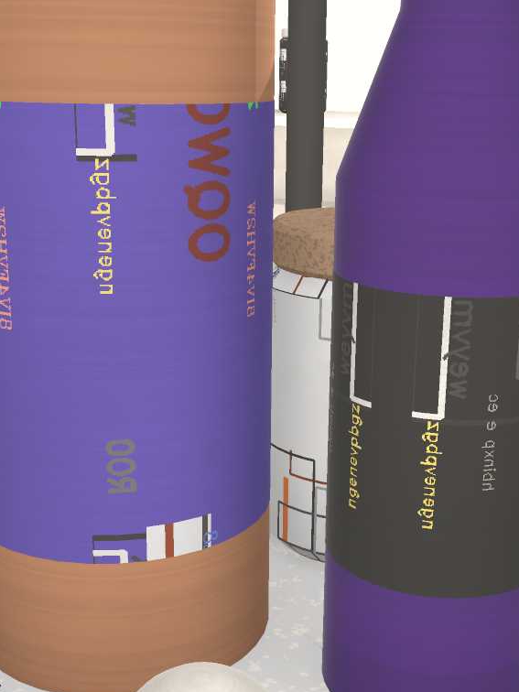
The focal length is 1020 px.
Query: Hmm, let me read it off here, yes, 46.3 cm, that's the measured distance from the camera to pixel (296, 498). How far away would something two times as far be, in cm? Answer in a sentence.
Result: That comes to 92.6 cm.
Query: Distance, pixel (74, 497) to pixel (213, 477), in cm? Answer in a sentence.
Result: I get 4.9 cm.
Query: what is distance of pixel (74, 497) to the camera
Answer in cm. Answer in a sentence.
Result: It's 35 cm away.
